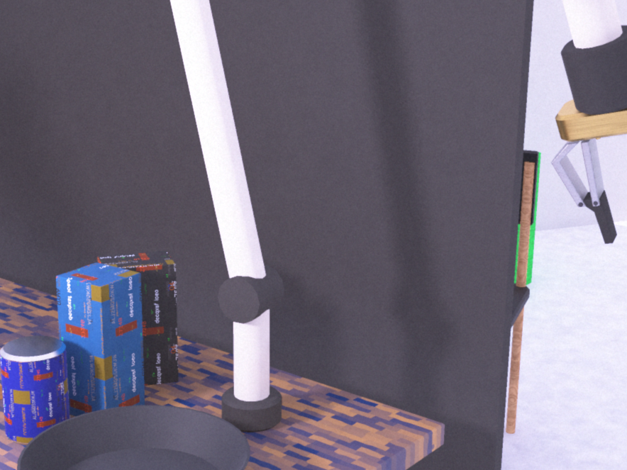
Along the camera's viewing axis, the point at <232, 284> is 120 cm out.
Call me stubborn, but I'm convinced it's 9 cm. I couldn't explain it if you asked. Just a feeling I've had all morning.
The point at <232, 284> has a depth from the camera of 120 cm.
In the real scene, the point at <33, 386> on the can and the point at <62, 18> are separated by 78 cm, point to point.
